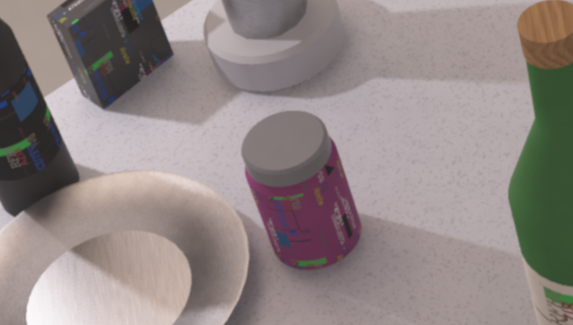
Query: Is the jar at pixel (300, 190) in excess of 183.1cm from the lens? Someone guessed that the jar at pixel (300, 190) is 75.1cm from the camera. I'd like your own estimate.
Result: No
